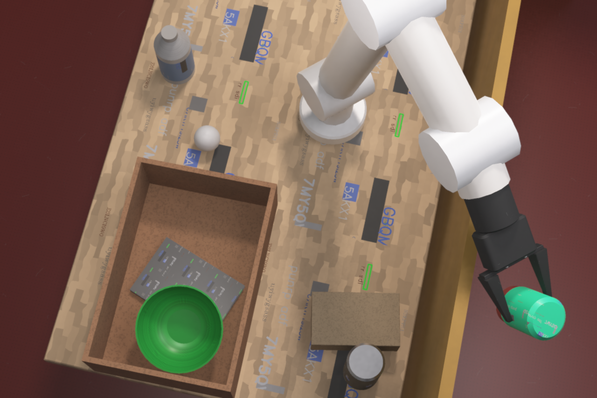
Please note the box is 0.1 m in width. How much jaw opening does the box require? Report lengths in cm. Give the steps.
Actual size ~ 10.0 cm (as stated)
There's nothing to calculate: the width is 10.0 cm.
